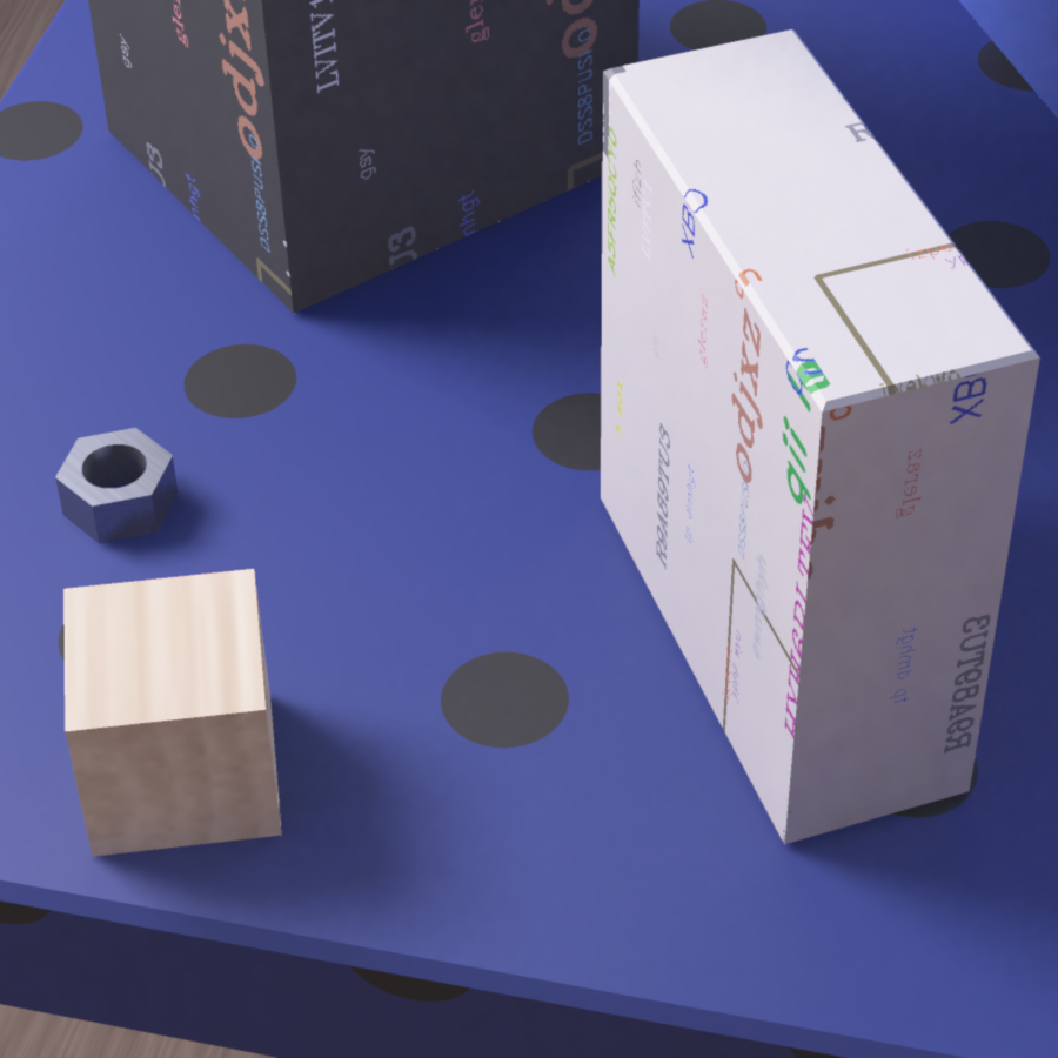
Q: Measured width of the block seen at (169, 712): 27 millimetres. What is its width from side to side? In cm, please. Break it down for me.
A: Physical span ~ 2.7 cm (your figure)
So the width is 2.7 cm.
